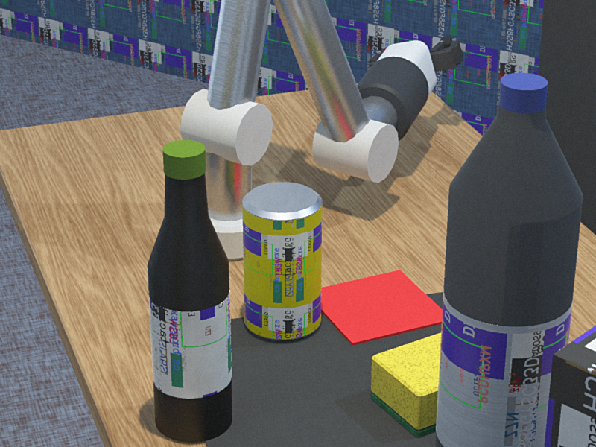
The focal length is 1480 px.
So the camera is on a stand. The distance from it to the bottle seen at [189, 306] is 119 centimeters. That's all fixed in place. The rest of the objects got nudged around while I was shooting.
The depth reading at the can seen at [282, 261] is 135 centimeters.
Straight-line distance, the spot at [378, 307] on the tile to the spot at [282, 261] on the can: 14 centimeters.
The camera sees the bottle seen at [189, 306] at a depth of 119 centimeters.
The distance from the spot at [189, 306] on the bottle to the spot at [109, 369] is 20 centimeters.
